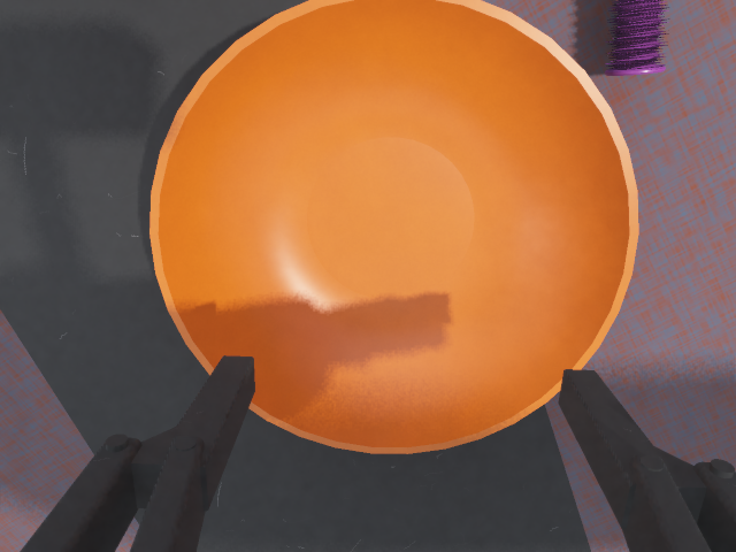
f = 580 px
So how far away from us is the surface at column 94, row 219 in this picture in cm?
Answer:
24 cm
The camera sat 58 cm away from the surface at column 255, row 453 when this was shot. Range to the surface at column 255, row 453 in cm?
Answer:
58 cm
